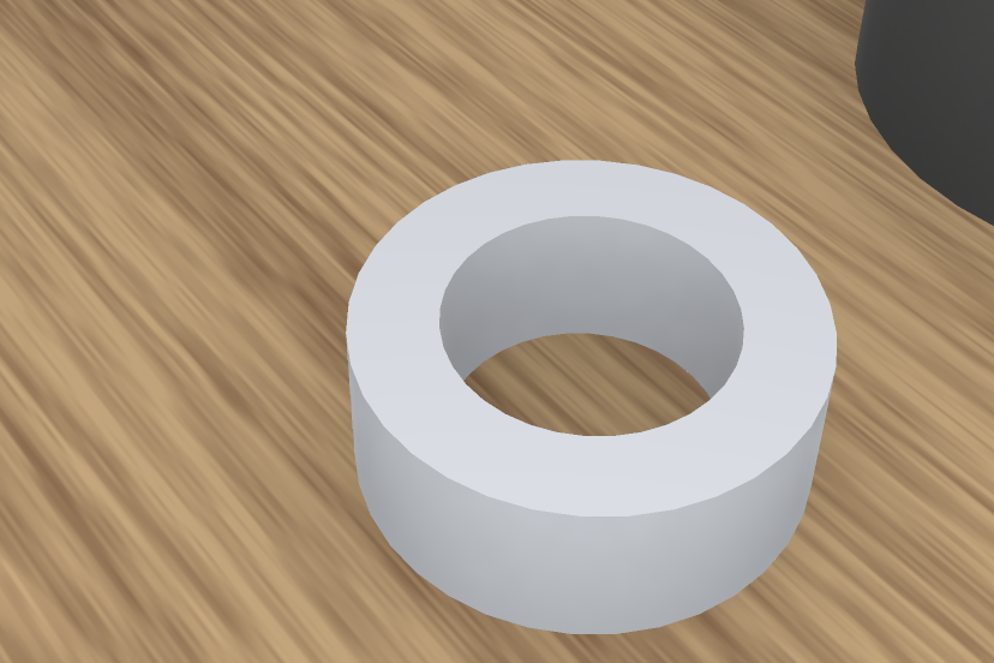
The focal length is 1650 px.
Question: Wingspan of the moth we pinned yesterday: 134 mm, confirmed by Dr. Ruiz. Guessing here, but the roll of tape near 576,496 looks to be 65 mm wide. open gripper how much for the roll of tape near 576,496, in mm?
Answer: 48 mm

